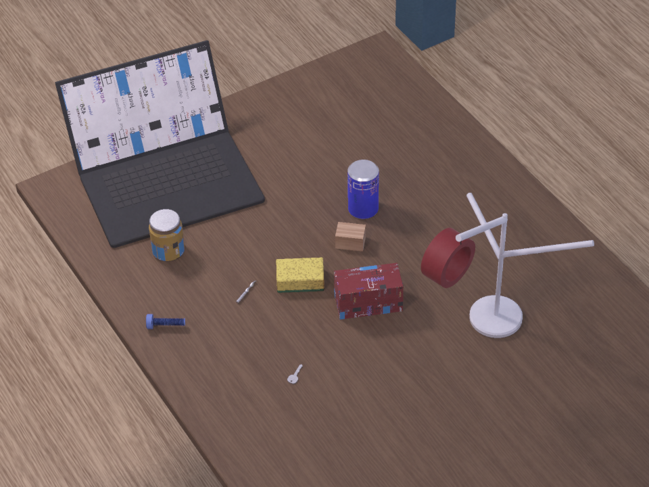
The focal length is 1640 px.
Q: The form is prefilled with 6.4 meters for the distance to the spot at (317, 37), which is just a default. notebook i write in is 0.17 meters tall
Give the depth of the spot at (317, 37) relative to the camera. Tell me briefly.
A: Looks like 5.31 meters.
